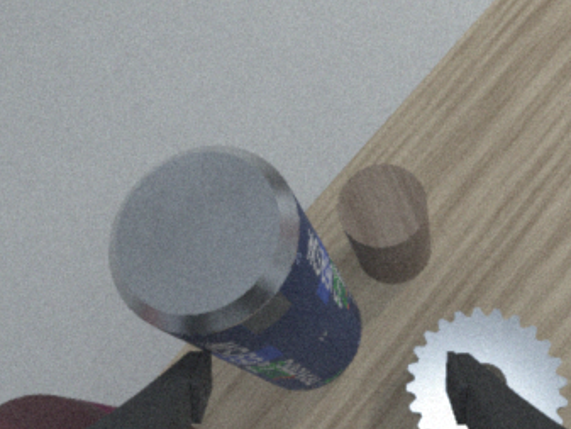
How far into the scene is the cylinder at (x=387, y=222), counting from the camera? roughly 24.5 cm
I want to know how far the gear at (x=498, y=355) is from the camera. roughly 24.7 cm
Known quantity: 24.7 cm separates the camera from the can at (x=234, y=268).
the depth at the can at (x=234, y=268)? 24.7 cm
